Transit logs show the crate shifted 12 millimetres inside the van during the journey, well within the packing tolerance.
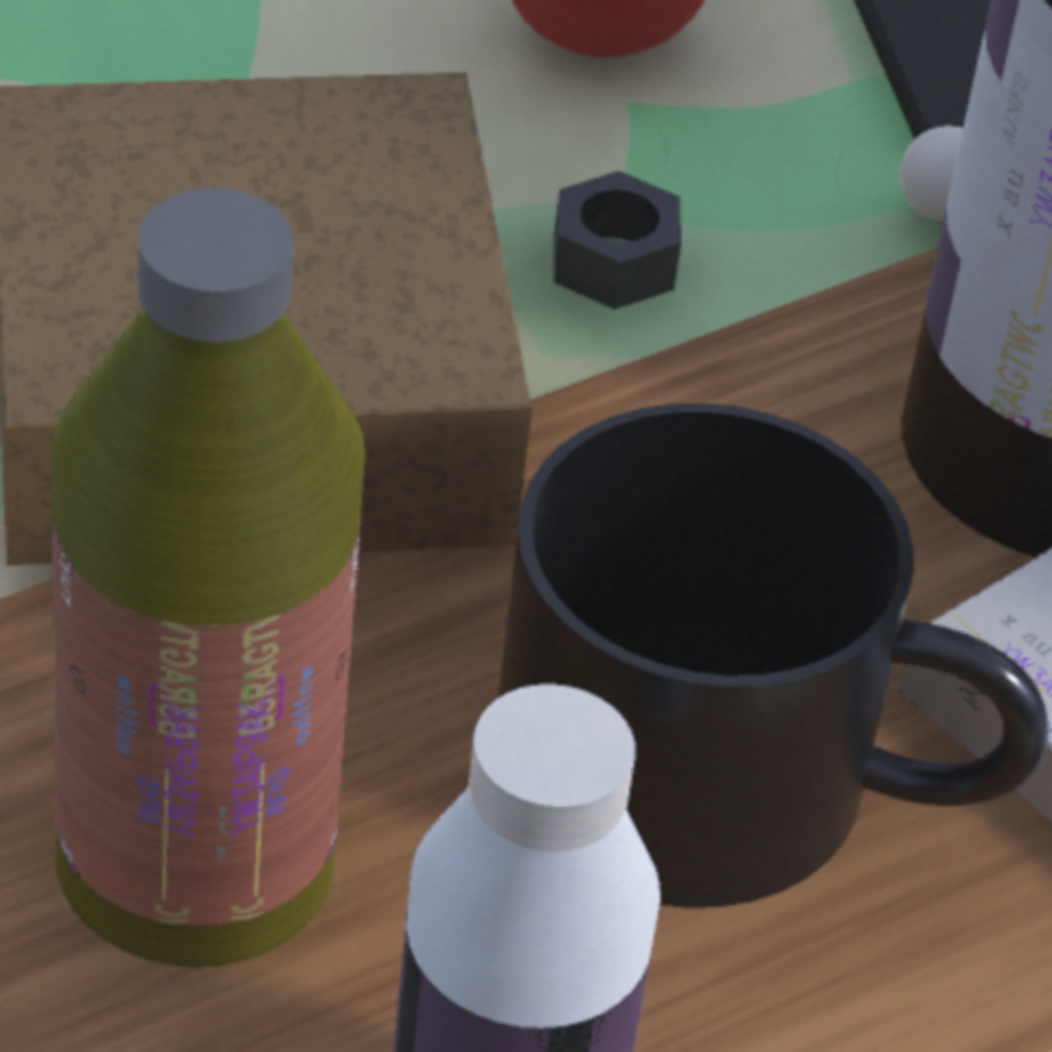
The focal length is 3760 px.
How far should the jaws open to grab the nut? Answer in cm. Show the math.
Depth ≈ 98.5 cm
Edges: (553, 239), (680, 239)
Size in the image = 680 − 553 = 127 px
Real size = depth × size in the image ÷ focal length = 98.5 × 127 ÷ 3760 = 3.3 cm
